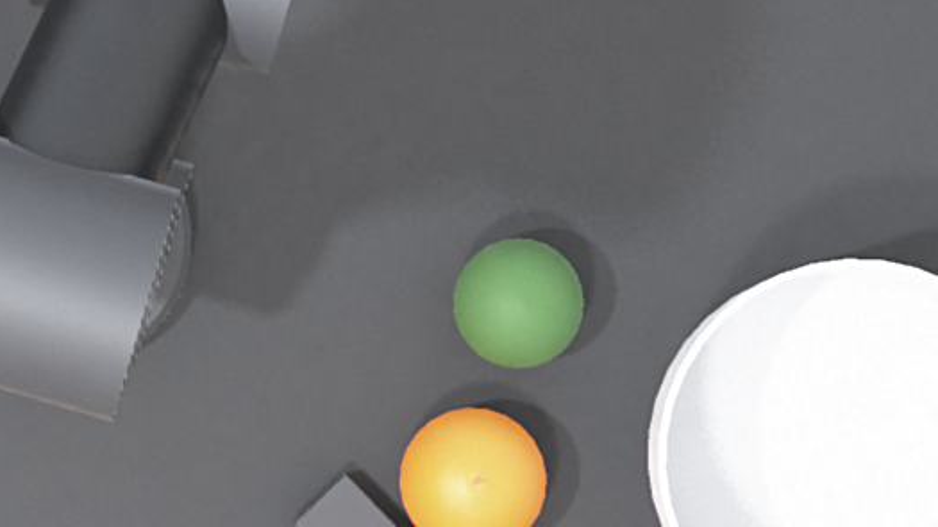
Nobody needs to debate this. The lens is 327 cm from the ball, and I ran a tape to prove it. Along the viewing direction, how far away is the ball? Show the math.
Depth ≈ 327.0 cm (given)
Answer: 327.0 cm
